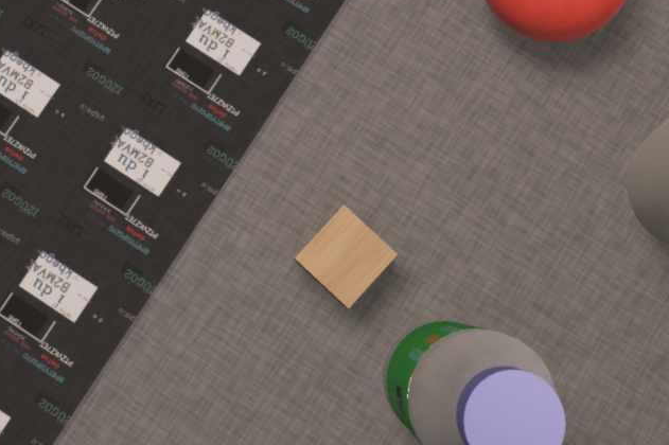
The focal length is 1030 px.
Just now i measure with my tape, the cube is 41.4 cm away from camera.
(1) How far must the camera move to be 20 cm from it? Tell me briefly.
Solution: That would be 21.4 cm.
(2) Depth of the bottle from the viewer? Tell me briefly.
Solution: In camera coordinates, the bottle has a depth of 30.3 cm.
